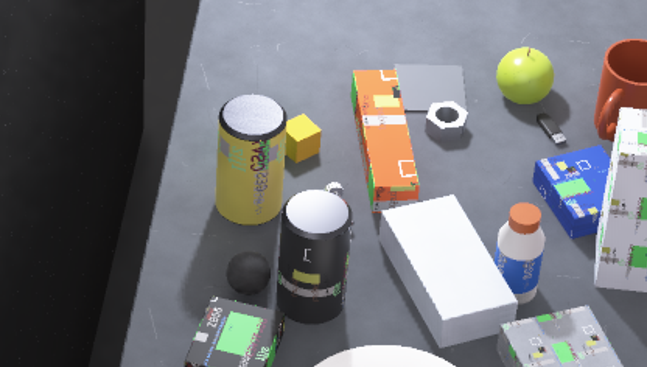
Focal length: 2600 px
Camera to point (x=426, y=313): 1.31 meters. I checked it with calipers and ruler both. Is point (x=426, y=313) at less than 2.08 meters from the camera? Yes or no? yes
